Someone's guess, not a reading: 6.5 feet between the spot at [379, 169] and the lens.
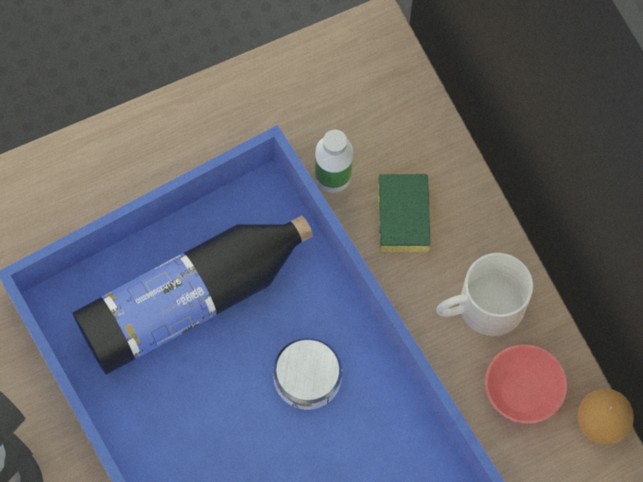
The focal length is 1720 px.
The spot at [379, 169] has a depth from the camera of 7.4 feet.
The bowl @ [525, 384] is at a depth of 7.1 feet.
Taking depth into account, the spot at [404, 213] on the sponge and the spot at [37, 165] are 1.6 feet apart.
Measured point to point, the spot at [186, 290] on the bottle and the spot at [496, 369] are 1.3 feet apart.
